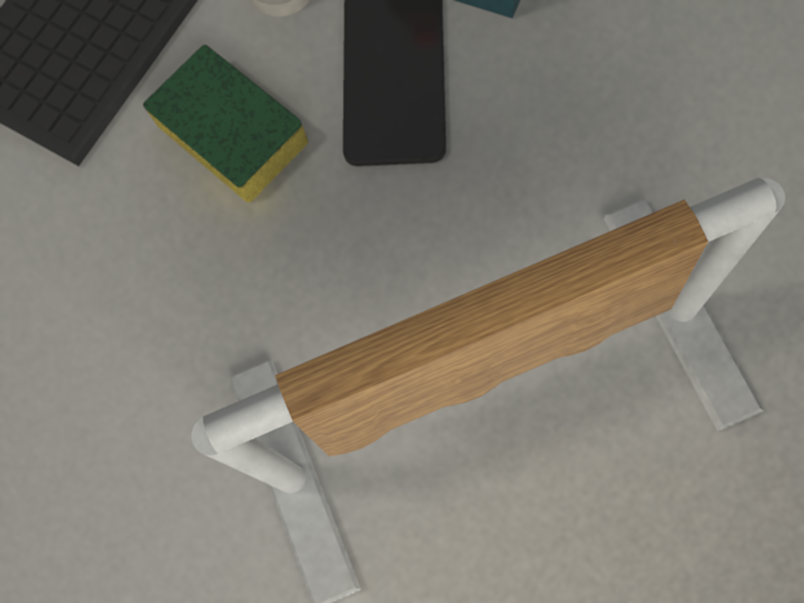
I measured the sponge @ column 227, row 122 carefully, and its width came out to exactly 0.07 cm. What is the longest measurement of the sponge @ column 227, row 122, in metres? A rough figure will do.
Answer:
0.1 m
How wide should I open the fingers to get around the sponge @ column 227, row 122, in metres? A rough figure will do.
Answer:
It looks closer to 0.07 m, so I'd double-check that 0.07 cm.
